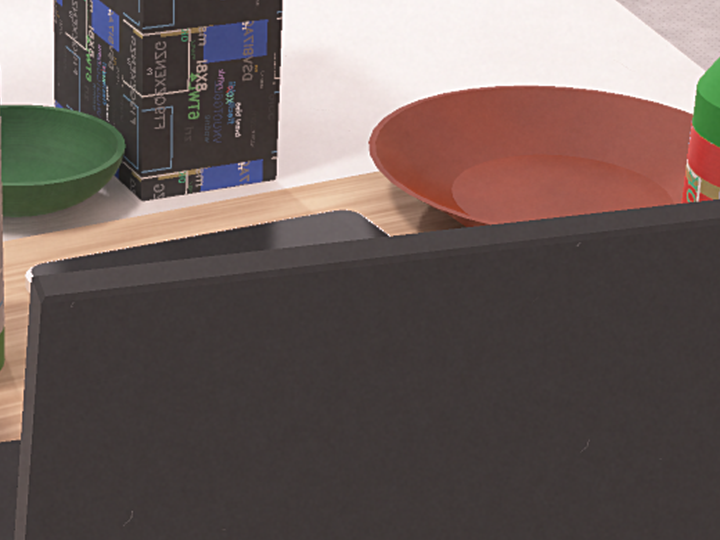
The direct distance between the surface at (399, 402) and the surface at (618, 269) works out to 5.4 cm.
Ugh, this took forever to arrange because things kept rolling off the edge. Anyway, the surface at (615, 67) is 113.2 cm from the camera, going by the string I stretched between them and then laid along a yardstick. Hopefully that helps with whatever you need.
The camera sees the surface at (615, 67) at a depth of 113.2 cm.
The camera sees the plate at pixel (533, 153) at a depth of 100.6 cm.
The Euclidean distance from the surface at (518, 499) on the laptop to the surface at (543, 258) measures 7.4 cm.
